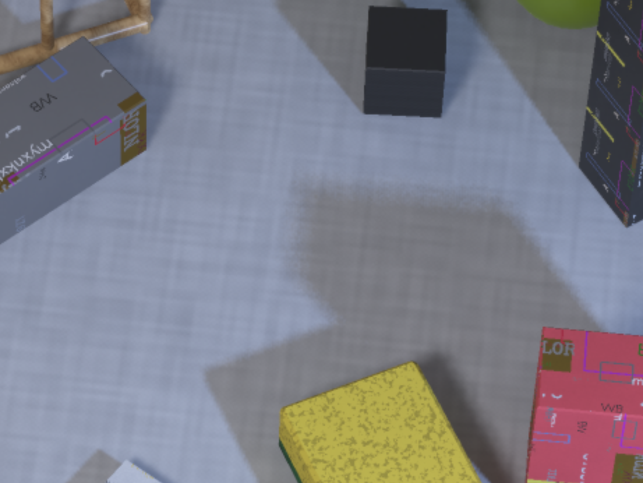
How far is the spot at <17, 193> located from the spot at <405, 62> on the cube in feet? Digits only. 0.6
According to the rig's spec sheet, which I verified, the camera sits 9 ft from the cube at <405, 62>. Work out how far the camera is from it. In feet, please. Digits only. 9
